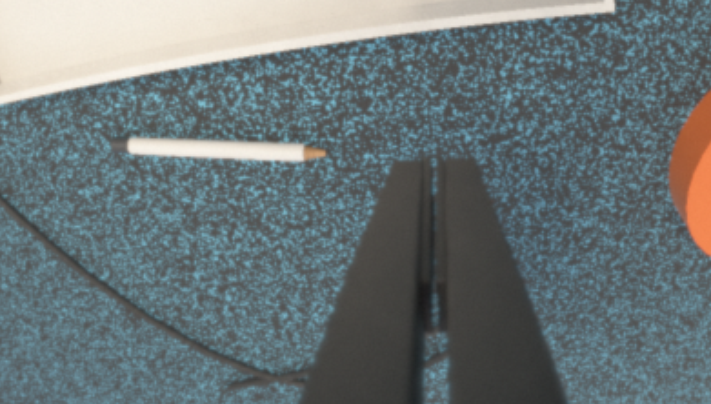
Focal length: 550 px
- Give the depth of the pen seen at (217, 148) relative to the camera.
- 24.1 cm
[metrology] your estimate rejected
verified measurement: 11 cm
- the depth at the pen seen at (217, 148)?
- 11 cm
